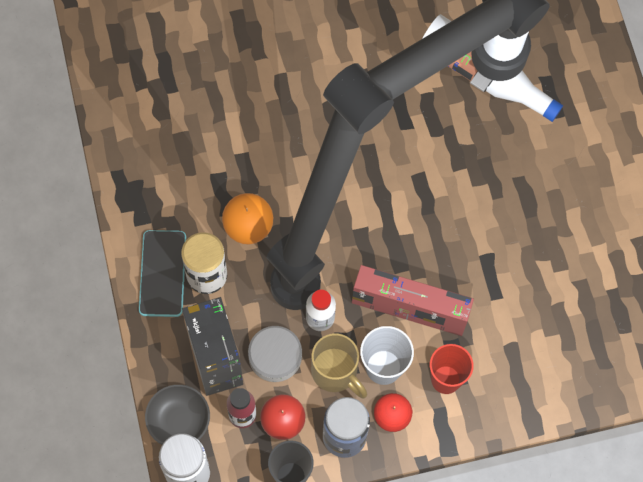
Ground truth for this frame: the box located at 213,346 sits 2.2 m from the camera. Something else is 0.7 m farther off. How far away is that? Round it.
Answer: 2.9 m
